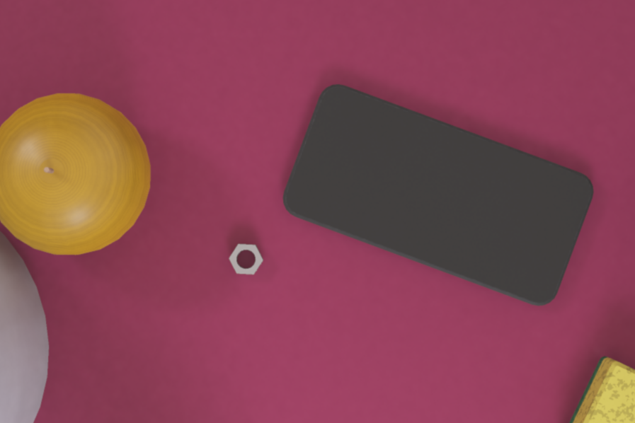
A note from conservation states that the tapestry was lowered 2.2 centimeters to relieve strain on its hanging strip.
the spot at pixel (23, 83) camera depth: 64.5 centimeters
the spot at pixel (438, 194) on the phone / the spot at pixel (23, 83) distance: 23.8 centimeters
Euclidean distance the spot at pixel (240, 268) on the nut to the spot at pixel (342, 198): 6.8 centimeters
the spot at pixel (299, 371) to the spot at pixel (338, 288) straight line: 5 centimeters
